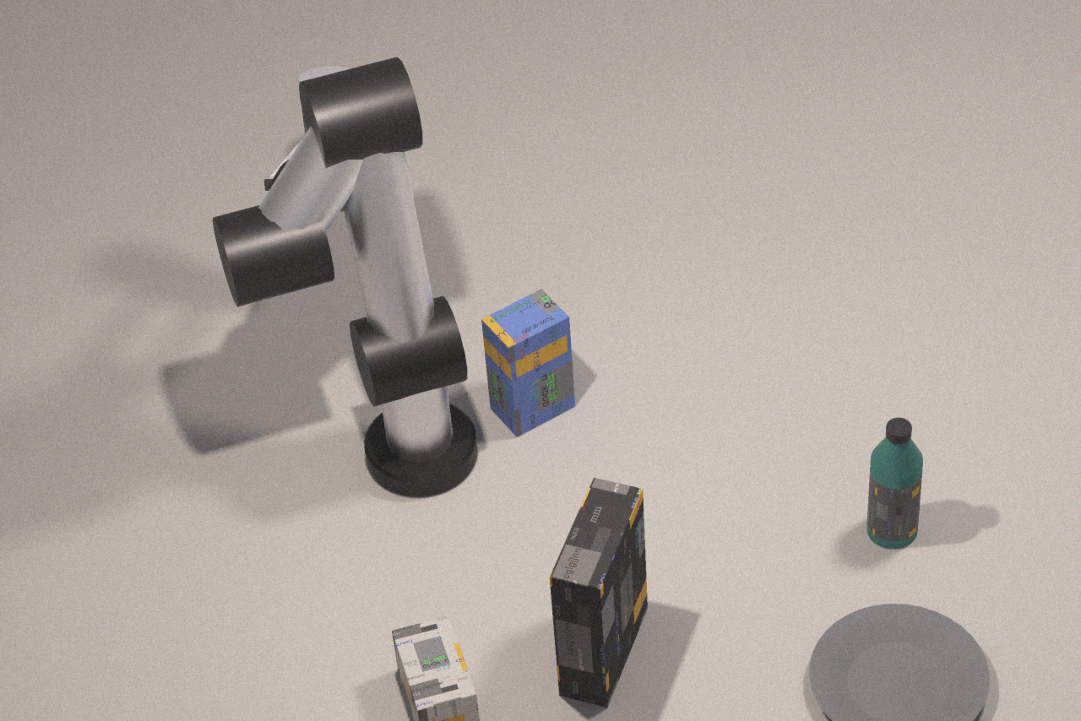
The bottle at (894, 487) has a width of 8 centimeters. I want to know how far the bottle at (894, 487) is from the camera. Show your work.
Real span ≈ 8.0 cm (as stated)
Opposite edges: (869, 482), (920, 485)
Apparent span = sqrt((920 - 869)^2 + (485 - 482)^2) = 51 px
Focal length ≈ 2580 px
Distance = focal length * real span / apparent span = 2580 * 8.0 / 51 = 404.7 cm
